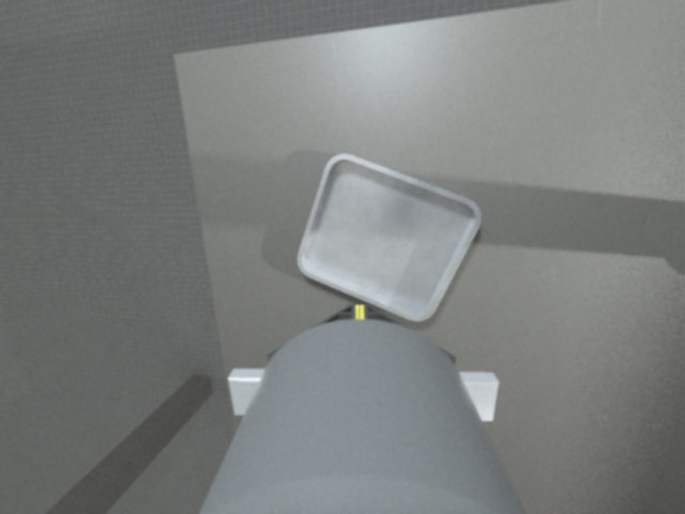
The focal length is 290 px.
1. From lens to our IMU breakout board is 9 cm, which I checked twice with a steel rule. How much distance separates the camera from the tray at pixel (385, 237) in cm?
~34.2 cm
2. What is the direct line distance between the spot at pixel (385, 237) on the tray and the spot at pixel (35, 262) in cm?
~239.6 cm
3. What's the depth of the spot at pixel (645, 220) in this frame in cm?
~28.6 cm
